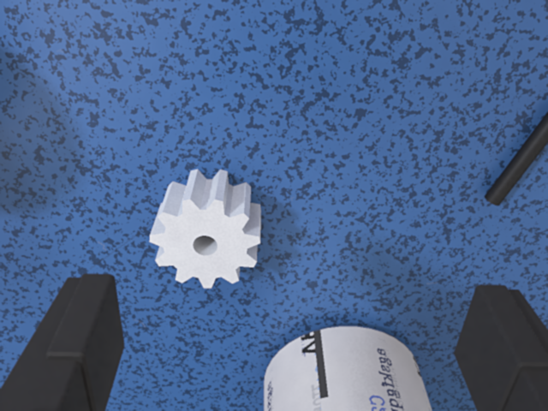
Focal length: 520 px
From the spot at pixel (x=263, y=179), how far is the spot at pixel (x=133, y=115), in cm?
5.3 cm

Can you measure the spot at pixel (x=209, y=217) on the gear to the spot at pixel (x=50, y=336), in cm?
Approximately 8.9 cm.

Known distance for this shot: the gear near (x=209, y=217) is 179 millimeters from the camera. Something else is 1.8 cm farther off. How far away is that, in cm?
It works out to 19.7 cm.

